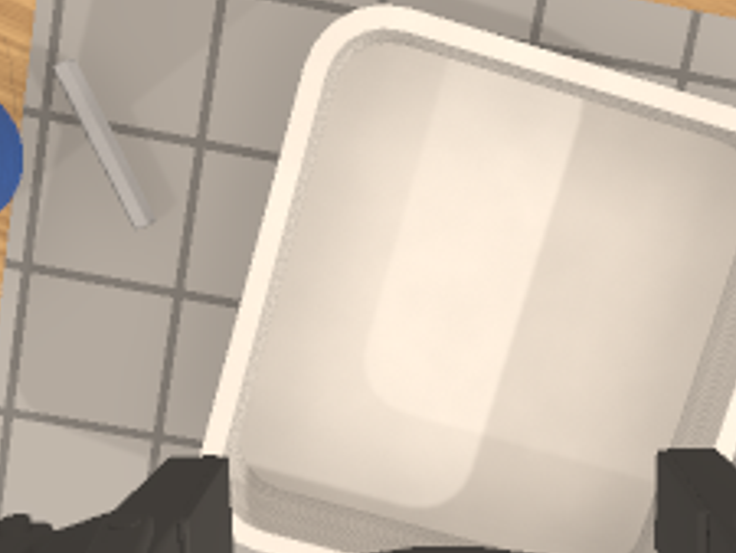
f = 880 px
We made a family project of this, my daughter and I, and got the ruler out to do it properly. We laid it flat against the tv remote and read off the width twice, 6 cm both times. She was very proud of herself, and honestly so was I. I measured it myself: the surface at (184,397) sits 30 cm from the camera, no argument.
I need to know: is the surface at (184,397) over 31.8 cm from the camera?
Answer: no
